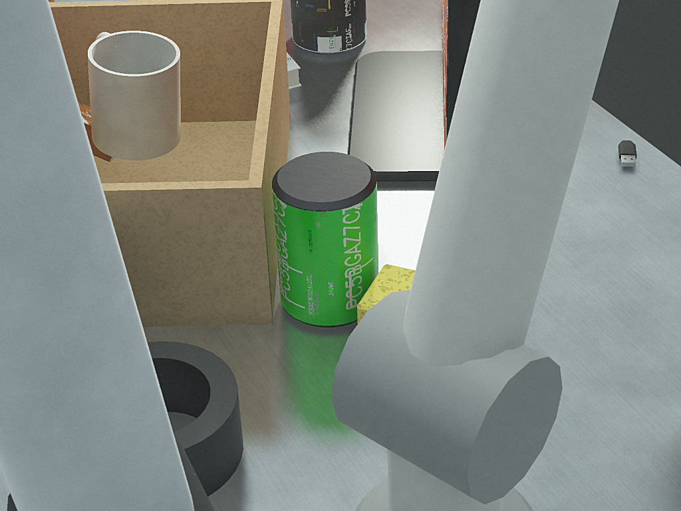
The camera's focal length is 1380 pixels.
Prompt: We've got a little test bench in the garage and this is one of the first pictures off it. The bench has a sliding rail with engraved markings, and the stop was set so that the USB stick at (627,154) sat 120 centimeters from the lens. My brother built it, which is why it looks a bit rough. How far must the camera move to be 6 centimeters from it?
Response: 114 centimeters

